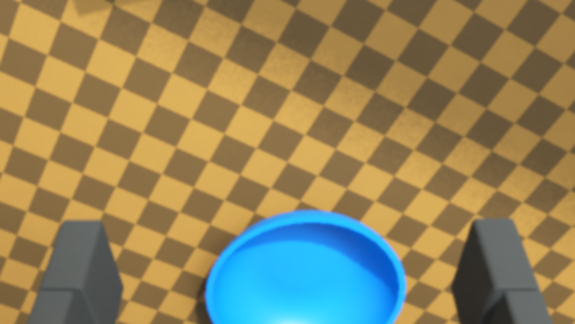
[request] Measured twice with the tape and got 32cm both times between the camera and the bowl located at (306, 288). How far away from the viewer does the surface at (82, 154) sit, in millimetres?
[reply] around 273 mm
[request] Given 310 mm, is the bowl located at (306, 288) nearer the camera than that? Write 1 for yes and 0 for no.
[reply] 0
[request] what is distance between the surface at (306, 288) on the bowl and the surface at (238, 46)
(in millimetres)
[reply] around 141 mm
